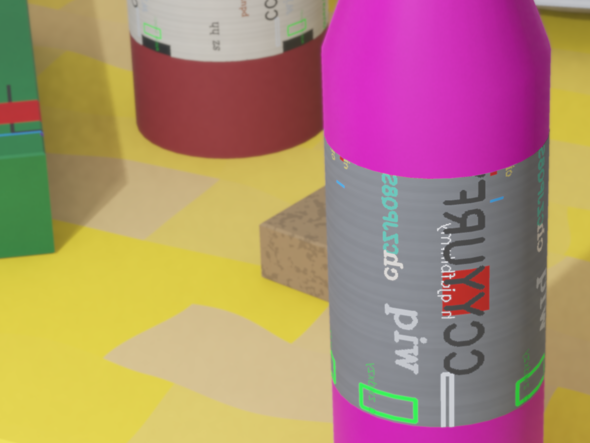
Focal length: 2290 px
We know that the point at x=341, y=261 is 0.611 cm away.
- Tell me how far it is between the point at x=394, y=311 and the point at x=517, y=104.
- About 0.065m.
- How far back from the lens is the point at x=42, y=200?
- About 0.784m.
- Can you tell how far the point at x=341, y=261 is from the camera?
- I think there's been a mix-up: it looks like 0.611m, not 0.611 cm.
